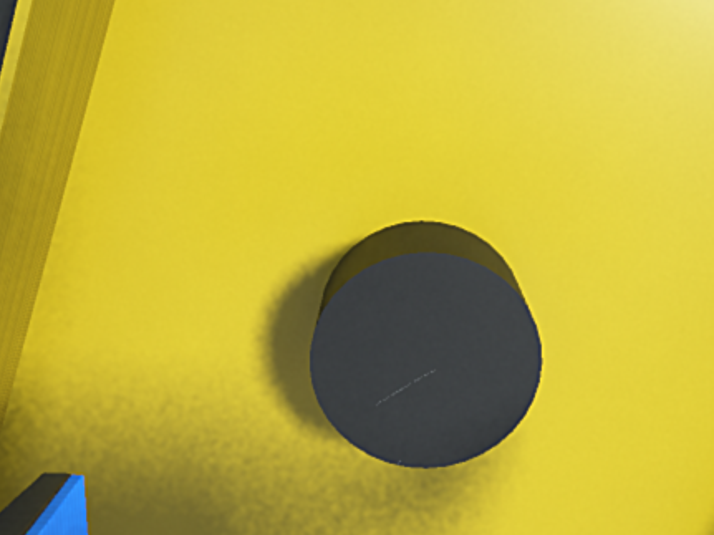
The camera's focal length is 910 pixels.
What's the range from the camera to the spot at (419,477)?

About 220 mm.

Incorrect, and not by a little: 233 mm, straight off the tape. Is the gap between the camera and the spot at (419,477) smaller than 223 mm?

No.

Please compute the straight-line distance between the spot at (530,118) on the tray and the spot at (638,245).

About 40 mm.

